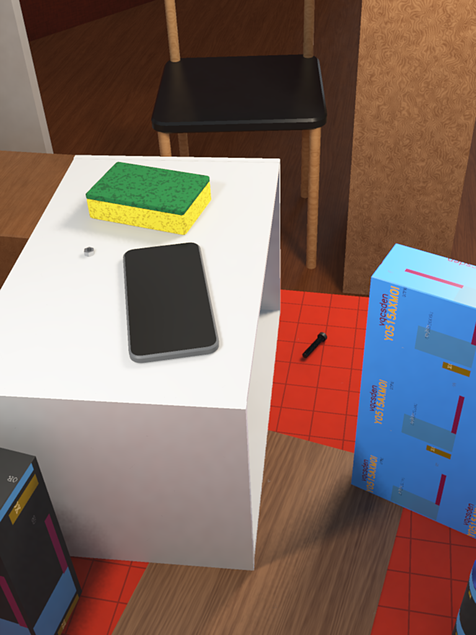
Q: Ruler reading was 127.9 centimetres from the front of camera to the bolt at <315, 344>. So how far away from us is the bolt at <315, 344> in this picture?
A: The camera is 127.9 centimetres from the bolt at <315, 344>.
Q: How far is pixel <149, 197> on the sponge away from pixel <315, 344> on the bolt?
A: Straight line: 42.3 centimetres.
